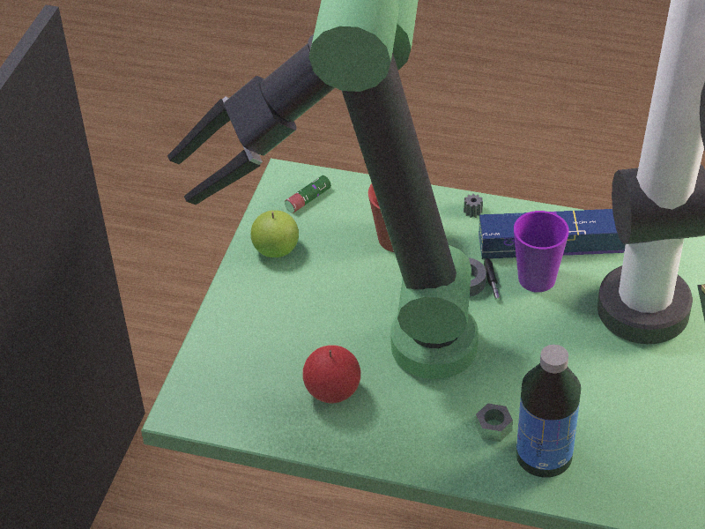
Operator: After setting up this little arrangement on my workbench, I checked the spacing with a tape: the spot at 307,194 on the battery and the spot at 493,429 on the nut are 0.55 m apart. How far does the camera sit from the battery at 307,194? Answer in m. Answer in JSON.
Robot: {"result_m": 2.31}
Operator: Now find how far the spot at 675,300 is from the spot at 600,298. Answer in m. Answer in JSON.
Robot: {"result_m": 0.11}
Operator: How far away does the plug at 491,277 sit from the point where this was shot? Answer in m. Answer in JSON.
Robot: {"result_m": 2.18}
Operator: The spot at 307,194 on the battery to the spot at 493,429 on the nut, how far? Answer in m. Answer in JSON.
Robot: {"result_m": 0.55}
